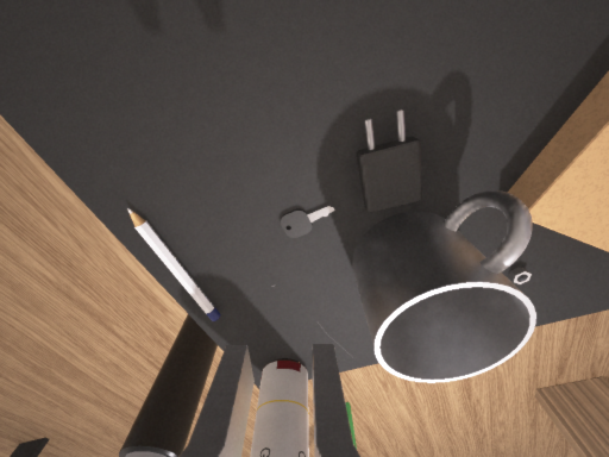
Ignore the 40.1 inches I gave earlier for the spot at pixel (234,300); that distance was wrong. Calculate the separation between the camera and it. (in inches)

The scene depth at the spot at pixel (234,300) is 9.4 inches.

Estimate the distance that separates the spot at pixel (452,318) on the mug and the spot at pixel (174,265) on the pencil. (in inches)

The Euclidean distance from the spot at pixel (452,318) on the mug to the spot at pixel (174,265) on the pencil measures 8.9 inches.

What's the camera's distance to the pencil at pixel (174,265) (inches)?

Relative to the camera, the pencil at pixel (174,265) sits at a depth of 8.1 inches.

